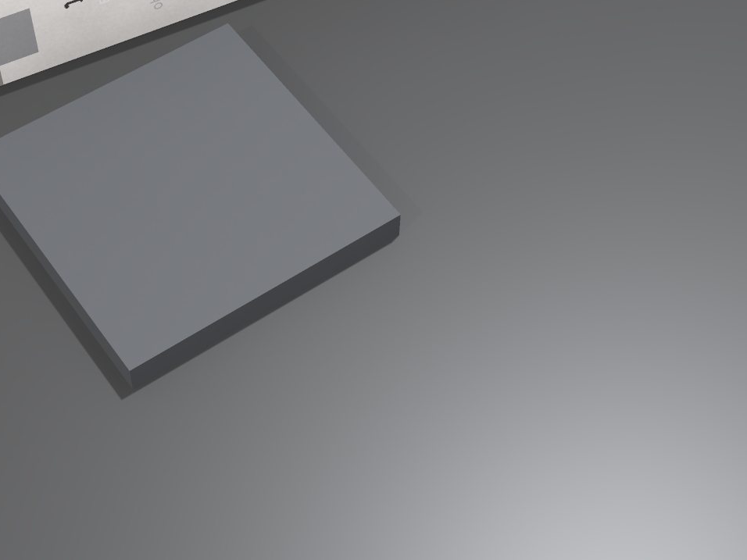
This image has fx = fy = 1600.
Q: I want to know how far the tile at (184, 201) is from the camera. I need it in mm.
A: Looks like 330 millimetres.
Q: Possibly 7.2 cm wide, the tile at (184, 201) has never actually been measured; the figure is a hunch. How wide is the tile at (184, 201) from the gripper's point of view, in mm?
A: Maybe 66 millimetres.
